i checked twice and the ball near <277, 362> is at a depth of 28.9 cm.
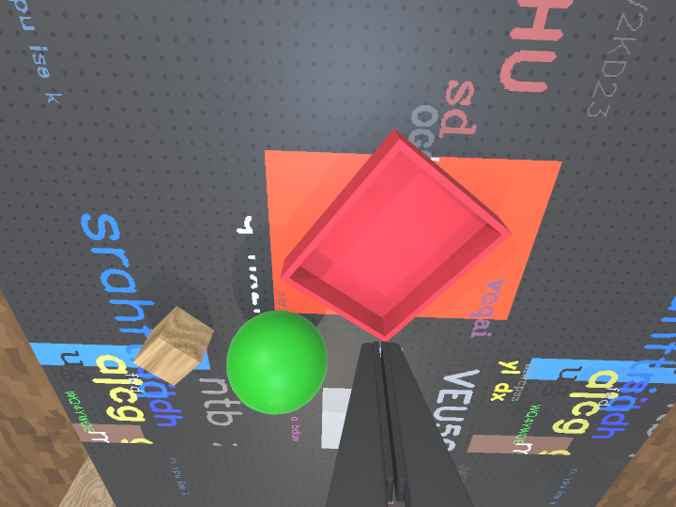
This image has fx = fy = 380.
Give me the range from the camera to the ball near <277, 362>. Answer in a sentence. The camera is 28.9 cm from the ball near <277, 362>.
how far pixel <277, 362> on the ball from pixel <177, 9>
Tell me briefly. Straight line: 24.4 cm.
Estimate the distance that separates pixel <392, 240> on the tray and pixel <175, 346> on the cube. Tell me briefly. Straight line: 20.5 cm.
